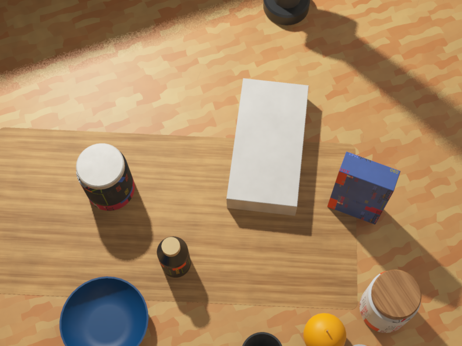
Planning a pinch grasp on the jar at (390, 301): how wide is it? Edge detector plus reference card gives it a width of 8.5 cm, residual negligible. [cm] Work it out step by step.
True size = 8.5 cm (as stated)
No estimate is needed, so the answer is 8.5 cm.
